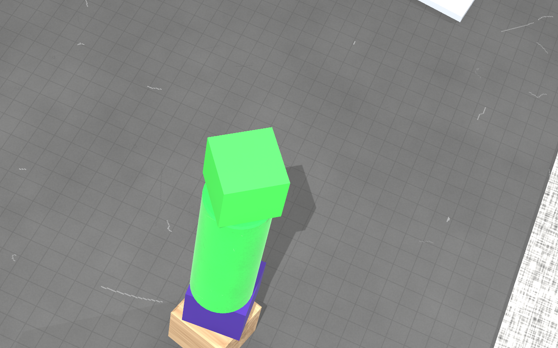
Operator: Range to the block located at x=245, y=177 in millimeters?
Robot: 390
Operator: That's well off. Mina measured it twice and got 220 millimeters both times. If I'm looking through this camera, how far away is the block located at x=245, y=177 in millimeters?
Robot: 220
